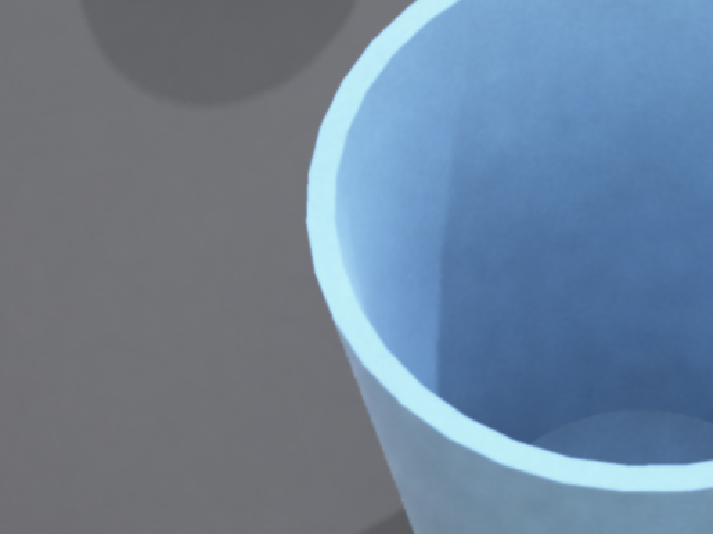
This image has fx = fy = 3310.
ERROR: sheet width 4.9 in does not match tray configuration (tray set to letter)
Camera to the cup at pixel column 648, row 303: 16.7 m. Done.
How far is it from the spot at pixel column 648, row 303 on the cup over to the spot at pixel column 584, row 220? 0.7 in
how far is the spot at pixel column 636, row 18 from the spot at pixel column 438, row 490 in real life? 2.5 in
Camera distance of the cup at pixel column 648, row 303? That 16.7 m doesn't fit this picture. I'd estimate 16.7 in.
